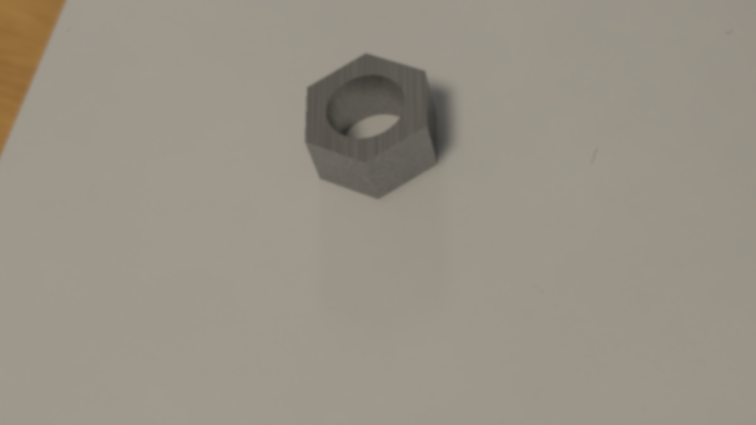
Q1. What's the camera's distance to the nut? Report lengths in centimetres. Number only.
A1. 22.7

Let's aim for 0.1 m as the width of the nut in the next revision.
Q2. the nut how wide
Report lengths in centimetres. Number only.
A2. 2

